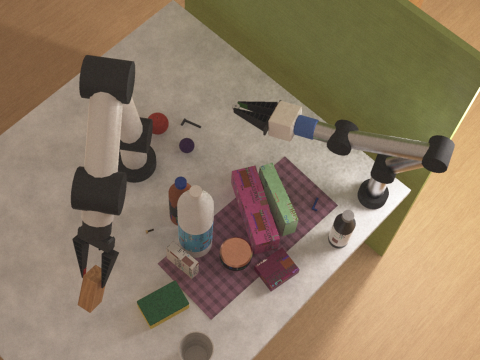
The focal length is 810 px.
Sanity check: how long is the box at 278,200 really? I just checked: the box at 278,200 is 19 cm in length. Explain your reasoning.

Physical size = 19.0 cm (your figure)
So the length is 19.0 cm.
